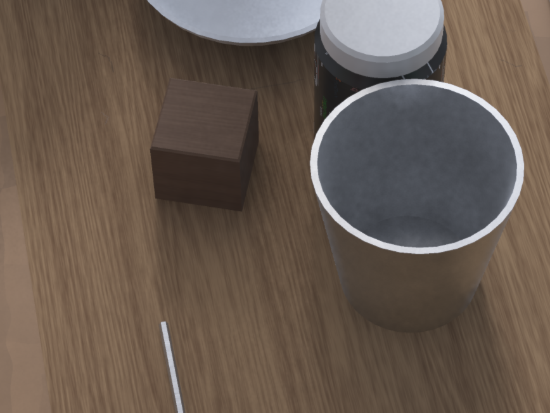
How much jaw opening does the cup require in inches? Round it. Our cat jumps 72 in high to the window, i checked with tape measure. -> approx. 3 in
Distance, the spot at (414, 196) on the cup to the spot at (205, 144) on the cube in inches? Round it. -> approx. 4 in
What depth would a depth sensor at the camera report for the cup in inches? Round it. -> approx. 38 in
